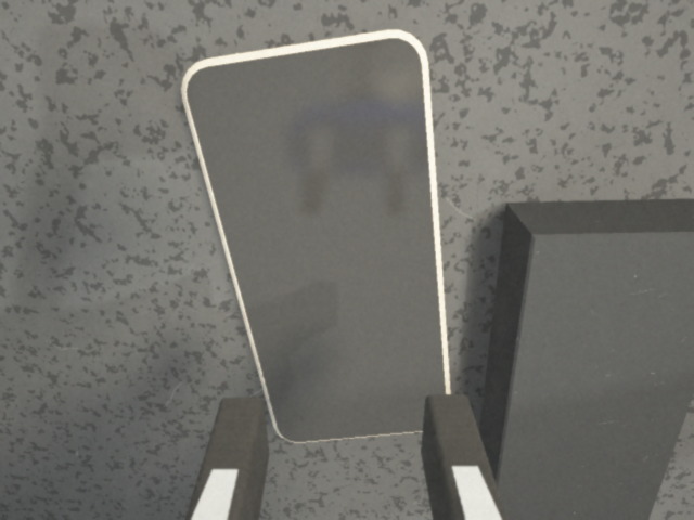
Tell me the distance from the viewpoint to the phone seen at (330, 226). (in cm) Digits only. 16.6
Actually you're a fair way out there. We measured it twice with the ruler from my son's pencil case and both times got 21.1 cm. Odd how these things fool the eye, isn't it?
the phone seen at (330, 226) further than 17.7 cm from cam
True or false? true
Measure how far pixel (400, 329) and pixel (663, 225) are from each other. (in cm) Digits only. 11.5
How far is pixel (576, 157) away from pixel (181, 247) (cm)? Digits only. 17.8
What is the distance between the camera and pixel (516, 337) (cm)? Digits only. 20.3
